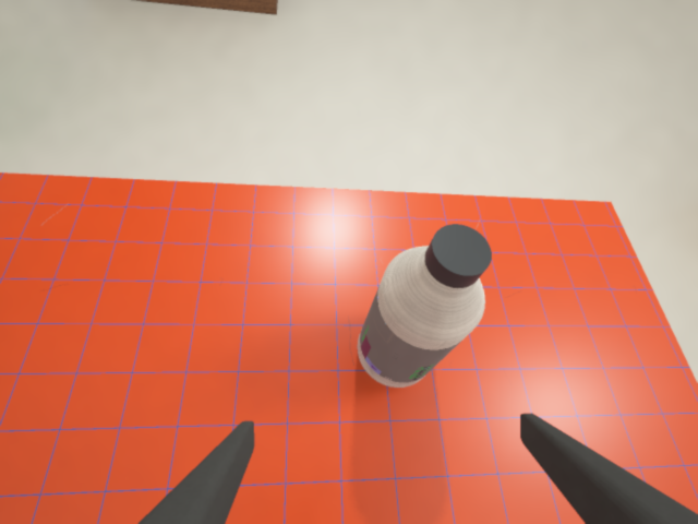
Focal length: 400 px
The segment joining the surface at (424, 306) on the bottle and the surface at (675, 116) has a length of 214.9 centimetres.
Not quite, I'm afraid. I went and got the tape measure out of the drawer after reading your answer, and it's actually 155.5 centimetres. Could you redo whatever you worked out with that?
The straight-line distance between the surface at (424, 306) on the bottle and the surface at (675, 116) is 155.5 centimetres.
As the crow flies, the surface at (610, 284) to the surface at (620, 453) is 11 centimetres.
